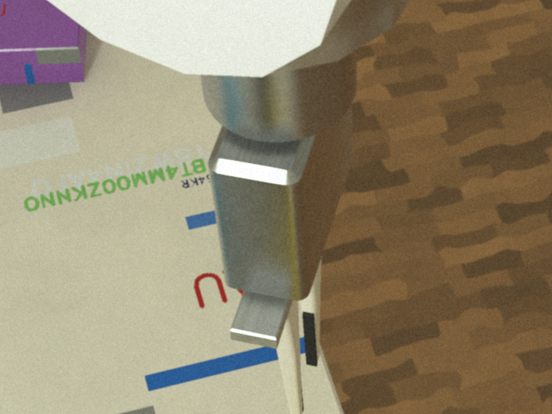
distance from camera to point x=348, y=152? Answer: 51.3 cm
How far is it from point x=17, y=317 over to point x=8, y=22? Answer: 17.5 cm
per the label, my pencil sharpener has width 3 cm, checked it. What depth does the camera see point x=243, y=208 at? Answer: 45.8 cm
